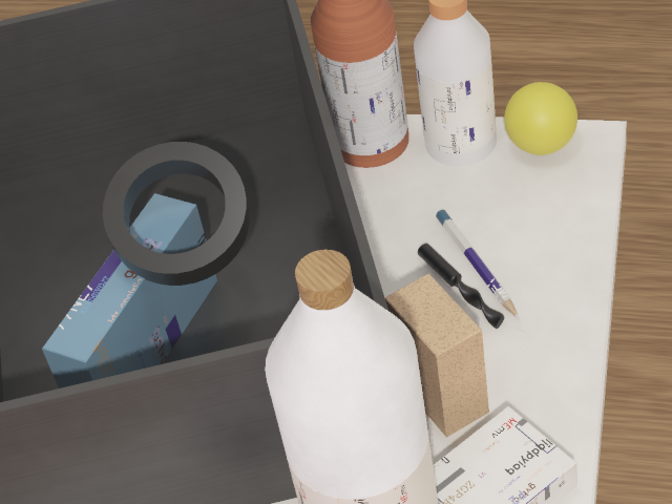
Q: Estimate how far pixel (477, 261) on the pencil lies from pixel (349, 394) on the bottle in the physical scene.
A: 0.392 m.
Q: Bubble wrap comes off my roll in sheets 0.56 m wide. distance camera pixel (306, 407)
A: 0.864 m.
